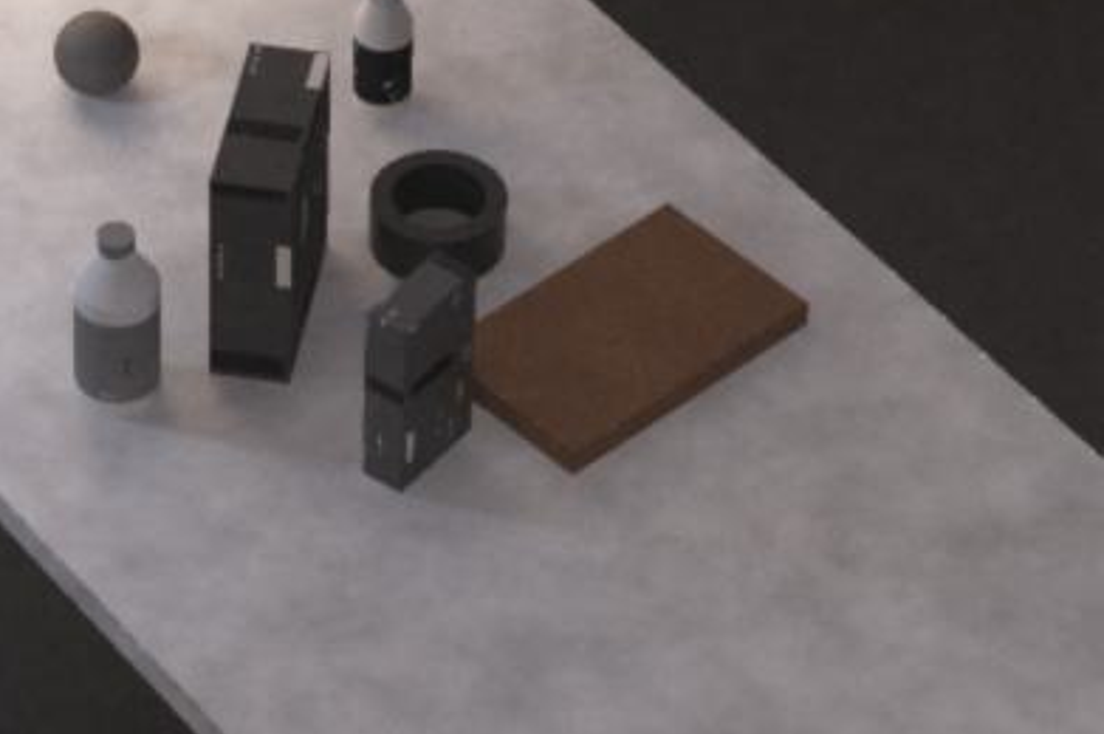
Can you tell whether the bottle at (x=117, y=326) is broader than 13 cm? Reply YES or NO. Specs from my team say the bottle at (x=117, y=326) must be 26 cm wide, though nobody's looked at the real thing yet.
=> NO
